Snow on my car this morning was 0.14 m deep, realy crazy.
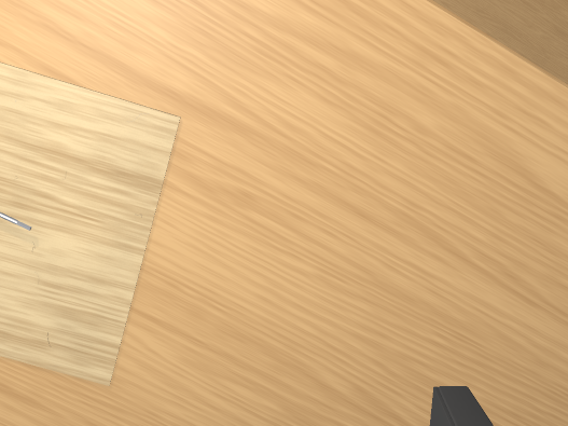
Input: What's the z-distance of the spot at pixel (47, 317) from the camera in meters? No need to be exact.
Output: Its depth is about 0.43 m.
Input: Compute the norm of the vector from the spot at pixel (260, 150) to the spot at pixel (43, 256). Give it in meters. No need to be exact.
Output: approx 0.17 m
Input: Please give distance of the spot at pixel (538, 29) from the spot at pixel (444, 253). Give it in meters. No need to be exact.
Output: That's roughly 0.94 m.
